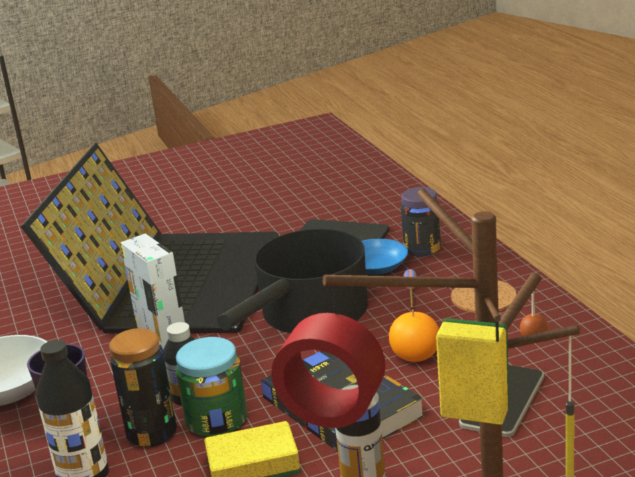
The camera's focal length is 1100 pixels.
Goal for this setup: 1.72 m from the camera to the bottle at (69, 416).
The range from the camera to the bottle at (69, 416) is 1.32 m.
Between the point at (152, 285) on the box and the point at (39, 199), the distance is 0.77 m.
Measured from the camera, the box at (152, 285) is 1.55 m away.
